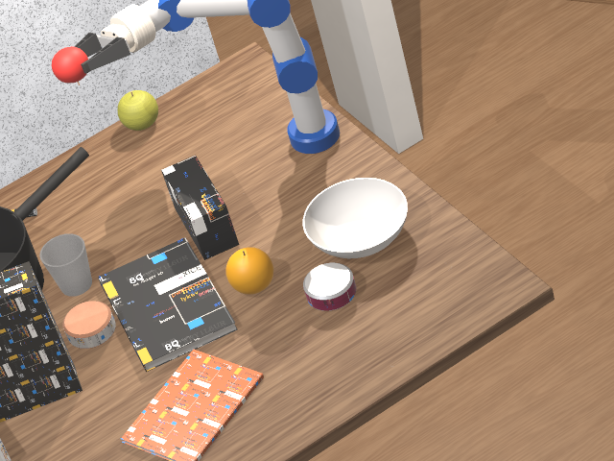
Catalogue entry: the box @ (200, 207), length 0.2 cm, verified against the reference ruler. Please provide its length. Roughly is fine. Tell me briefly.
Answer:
0.2 cm can't be right. It looks like about 0.2 m.
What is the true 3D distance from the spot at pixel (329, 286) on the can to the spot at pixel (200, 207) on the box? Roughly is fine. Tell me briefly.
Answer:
Estimated: 0.3 m.
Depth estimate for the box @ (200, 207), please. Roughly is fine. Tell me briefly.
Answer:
About 3.4 m.
